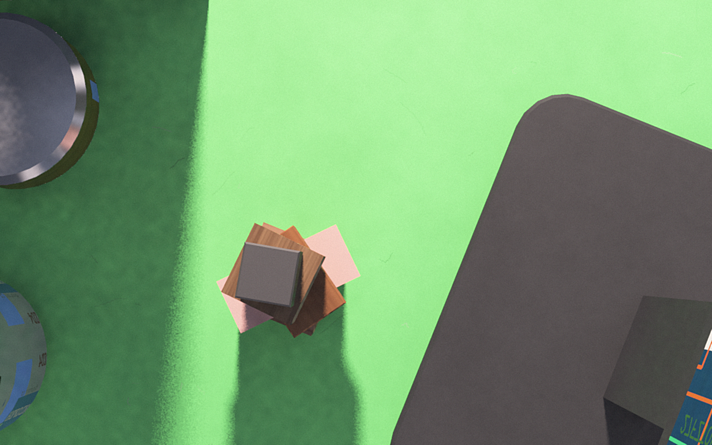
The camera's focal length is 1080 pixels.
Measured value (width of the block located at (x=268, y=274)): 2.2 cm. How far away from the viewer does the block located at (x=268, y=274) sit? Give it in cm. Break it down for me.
Physical span = 2.2 cm, as given
Edges: (240, 269), (297, 279)
Span in pixels = √((297 − 240)² + (279 − 269)²) = 58 px
Distance = focal length × physical span / span in pixels = 1080 × 2.2 / 58 = 41.0 cm
